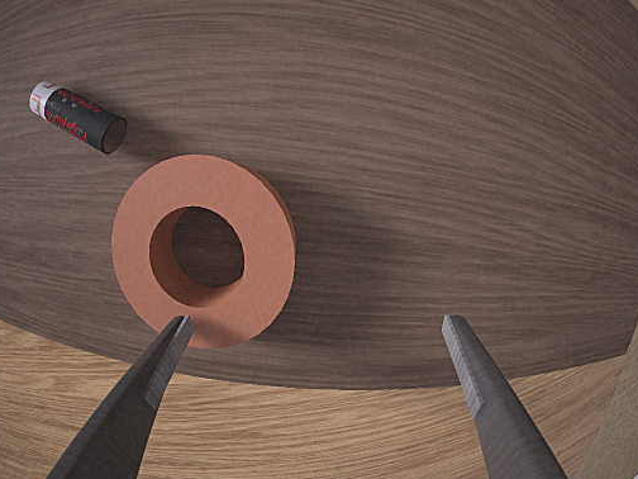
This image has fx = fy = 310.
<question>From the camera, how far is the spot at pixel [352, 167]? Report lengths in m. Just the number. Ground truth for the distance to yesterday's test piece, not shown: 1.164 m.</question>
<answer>0.106</answer>
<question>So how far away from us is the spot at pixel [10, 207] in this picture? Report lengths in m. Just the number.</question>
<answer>0.099</answer>
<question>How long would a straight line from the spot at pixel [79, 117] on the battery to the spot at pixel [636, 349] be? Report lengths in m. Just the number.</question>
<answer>2.276</answer>
